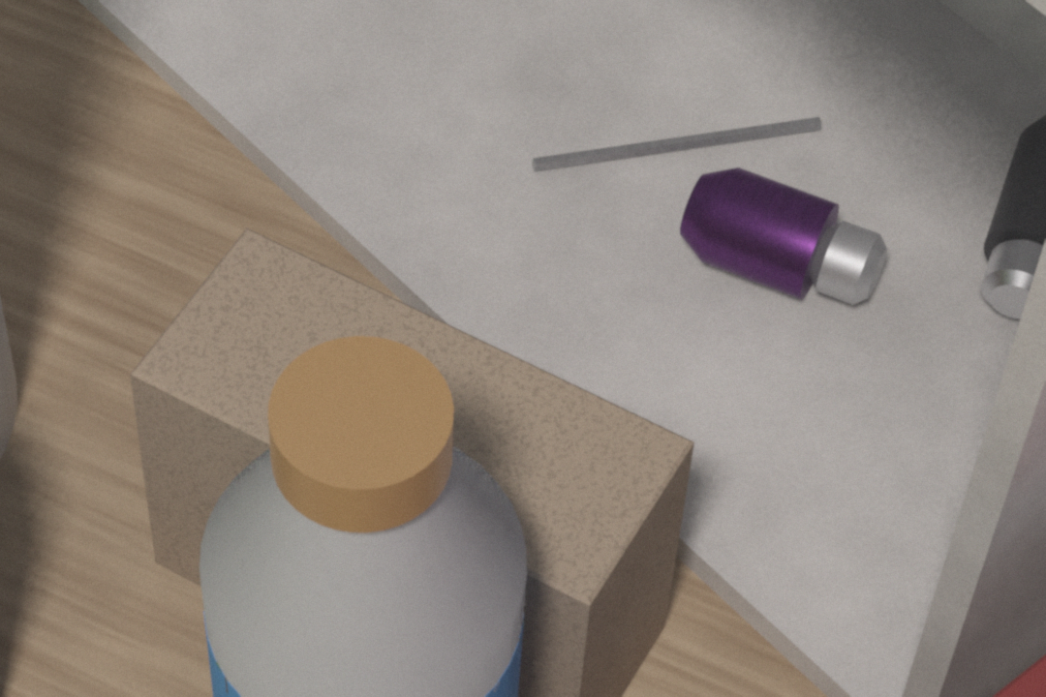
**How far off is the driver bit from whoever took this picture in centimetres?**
66

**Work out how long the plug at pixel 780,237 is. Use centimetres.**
4.6

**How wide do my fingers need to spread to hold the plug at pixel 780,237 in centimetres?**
2.3

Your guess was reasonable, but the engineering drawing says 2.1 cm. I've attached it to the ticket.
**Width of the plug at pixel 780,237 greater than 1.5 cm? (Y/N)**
Y

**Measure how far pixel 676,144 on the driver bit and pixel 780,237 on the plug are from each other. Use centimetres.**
4.6

